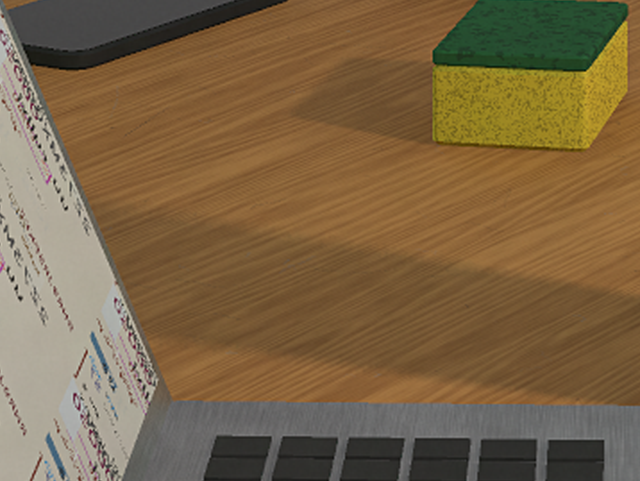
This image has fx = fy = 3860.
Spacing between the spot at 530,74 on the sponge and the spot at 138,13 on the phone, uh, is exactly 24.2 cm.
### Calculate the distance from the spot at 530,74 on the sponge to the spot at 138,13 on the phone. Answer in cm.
24.2 cm

